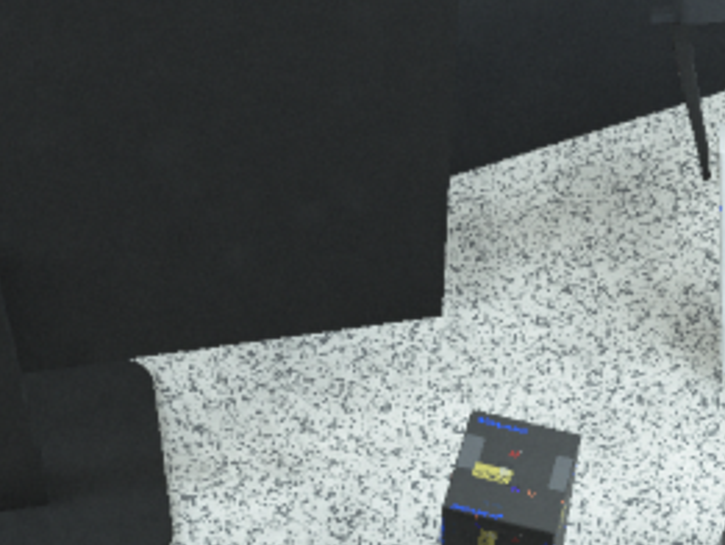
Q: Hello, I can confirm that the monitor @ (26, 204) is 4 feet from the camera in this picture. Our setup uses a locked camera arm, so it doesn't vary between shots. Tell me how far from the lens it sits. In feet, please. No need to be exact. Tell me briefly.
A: That's given as 4 feet.
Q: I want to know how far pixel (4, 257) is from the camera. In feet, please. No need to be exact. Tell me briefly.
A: That's 4 feet.
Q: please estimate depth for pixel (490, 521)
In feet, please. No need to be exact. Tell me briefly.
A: Depth: 4 feet.
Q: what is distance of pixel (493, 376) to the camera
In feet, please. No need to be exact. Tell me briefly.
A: 5 feet from the camera.
